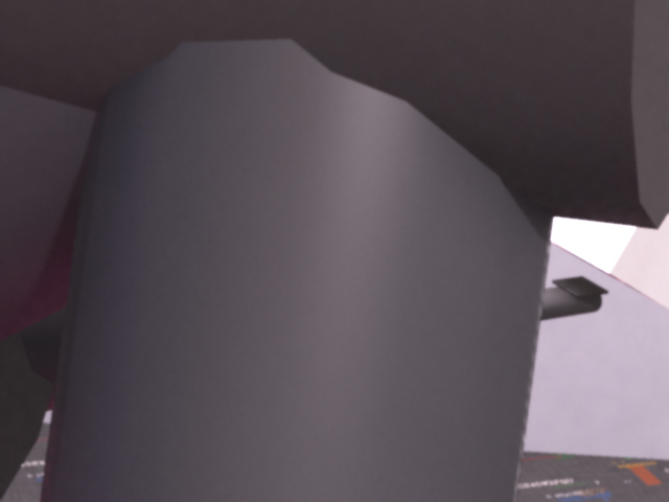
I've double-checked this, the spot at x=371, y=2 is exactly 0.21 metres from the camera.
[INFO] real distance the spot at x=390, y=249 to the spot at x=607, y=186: 0.031 metres
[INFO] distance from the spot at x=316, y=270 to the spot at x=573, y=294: 0.32 metres
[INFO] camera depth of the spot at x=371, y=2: 0.21 metres
